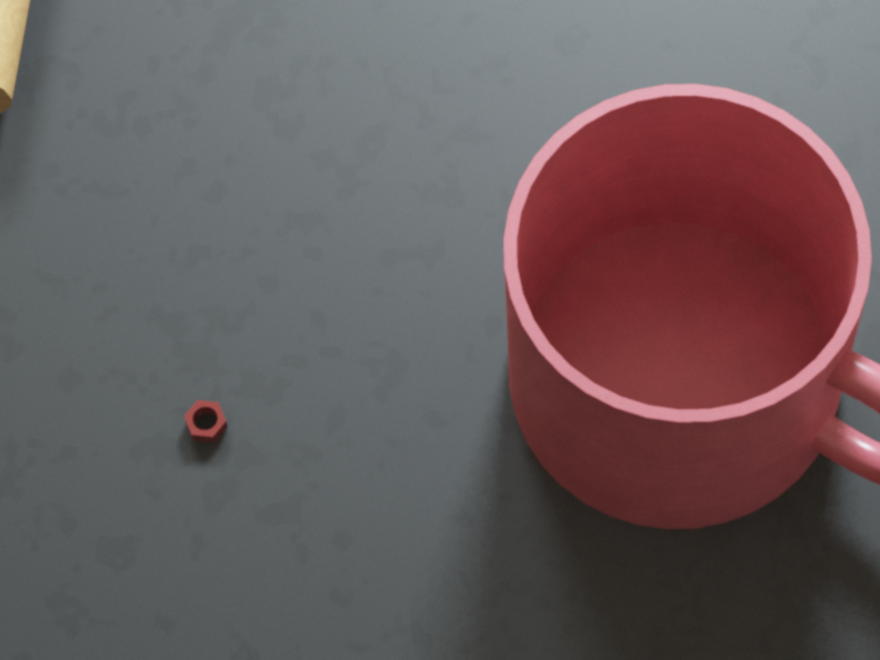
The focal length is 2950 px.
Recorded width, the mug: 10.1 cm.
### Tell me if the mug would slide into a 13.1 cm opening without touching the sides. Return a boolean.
True

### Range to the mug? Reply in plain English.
Measured from the camera, the mug is 89.7 cm away.

